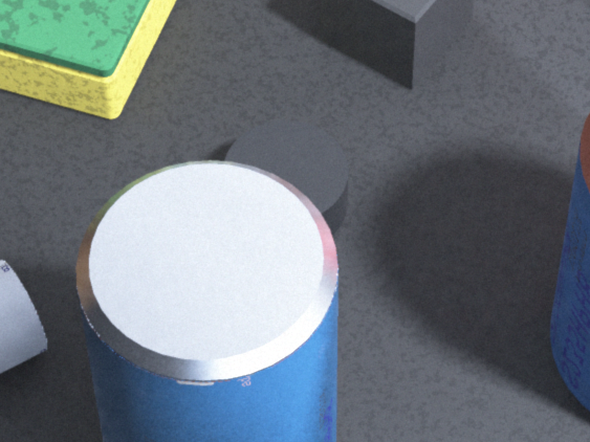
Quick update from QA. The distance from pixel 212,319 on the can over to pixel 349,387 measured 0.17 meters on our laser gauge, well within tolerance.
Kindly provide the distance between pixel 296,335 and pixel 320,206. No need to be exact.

0.19 meters

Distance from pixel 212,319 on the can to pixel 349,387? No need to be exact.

0.17 meters

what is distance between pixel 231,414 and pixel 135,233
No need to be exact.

0.08 meters

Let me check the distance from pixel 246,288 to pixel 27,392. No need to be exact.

0.19 meters

